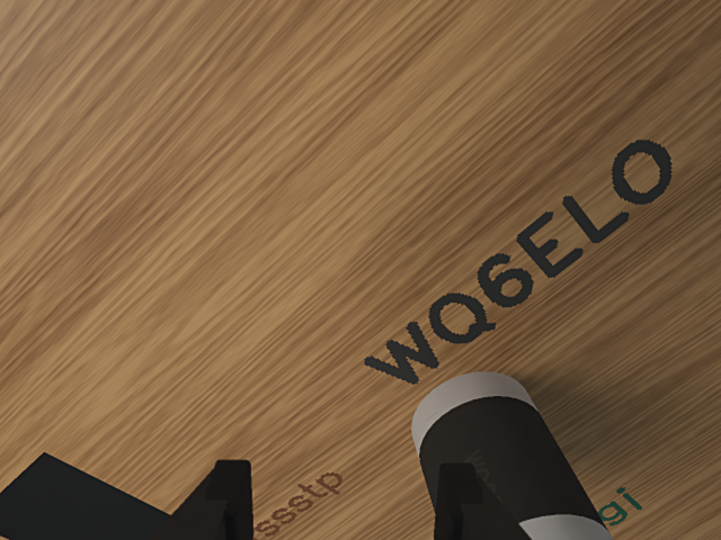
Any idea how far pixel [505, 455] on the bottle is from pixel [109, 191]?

About 156 mm.

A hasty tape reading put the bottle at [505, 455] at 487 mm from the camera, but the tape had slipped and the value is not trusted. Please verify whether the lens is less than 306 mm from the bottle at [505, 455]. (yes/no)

Yes.

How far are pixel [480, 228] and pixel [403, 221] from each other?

About 28 mm.

